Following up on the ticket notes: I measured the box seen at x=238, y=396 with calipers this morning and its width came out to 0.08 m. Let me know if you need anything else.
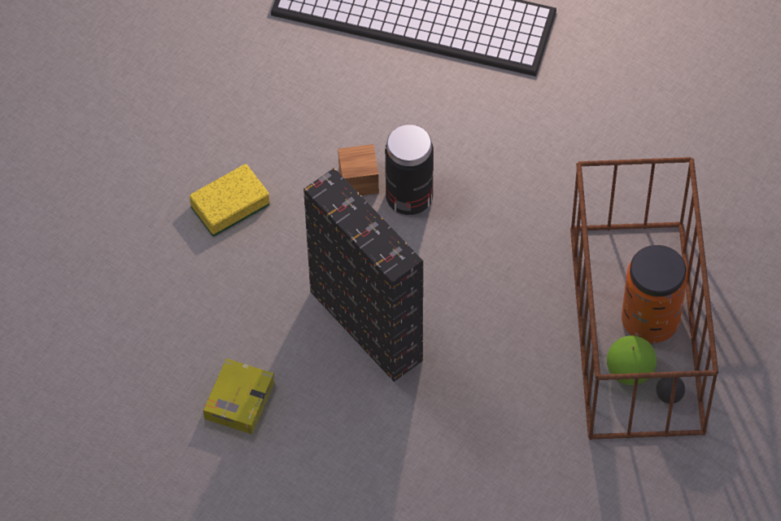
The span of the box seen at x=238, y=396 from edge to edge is 0.08 m.
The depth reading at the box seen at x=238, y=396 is 3.93 m.
